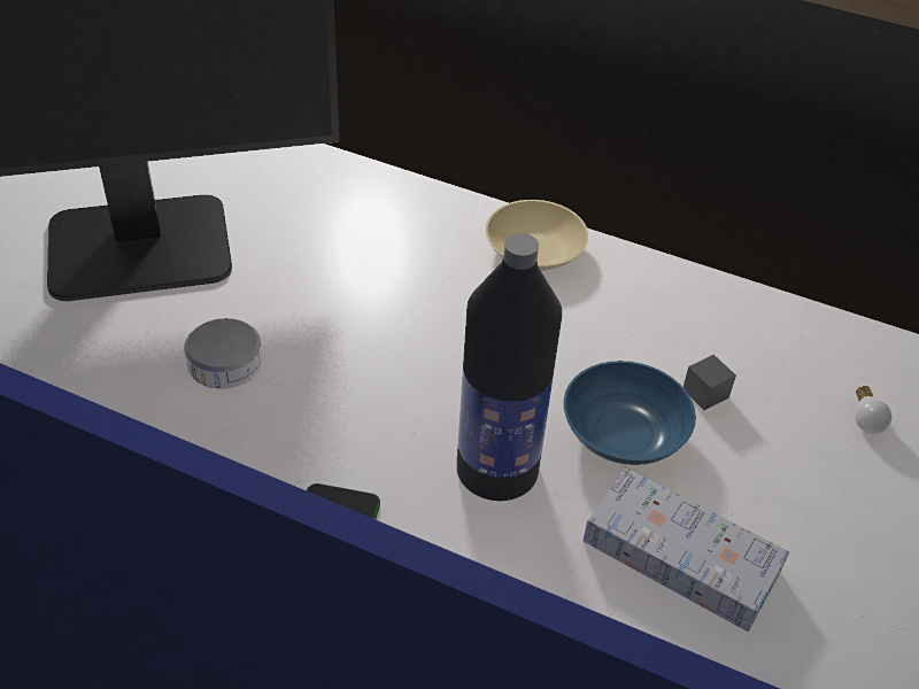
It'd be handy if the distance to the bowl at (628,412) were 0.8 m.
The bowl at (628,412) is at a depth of 1.3 m.
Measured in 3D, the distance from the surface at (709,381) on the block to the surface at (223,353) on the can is 0.5 m.
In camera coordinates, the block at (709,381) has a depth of 1.2 m.
